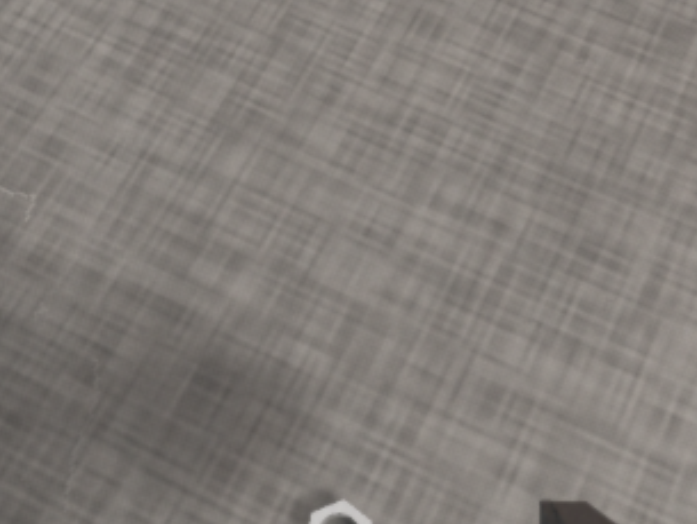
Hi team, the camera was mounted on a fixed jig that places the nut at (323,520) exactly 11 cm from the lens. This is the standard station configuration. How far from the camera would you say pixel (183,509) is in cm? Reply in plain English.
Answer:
The distance between the lens and pixel (183,509) is 11.5 cm.
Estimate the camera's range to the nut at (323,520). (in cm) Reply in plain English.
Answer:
Along the camera's viewing axis, the nut at (323,520) is 11 cm out.
